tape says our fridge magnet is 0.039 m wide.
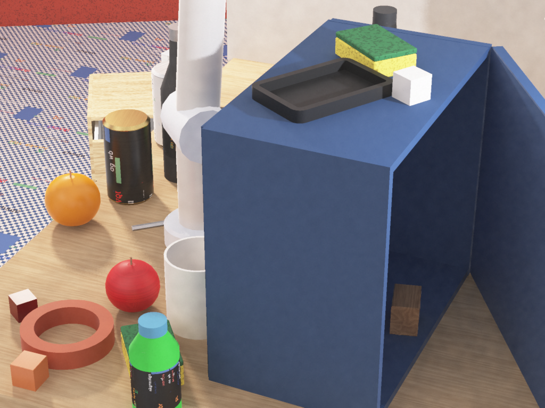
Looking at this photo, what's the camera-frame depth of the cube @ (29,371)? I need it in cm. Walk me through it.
Actual size ≈ 4.5 cm
Edge pixels: (10, 366), (48, 375)
Apparent size = √((48 − 10)² + (375 − 366)²) = 39 px
Focal length ≈ 1240 px
Depth = focal length × actual size ÷ apparent size = 1240 × 4.5 ÷ 39 = 143.1 cm
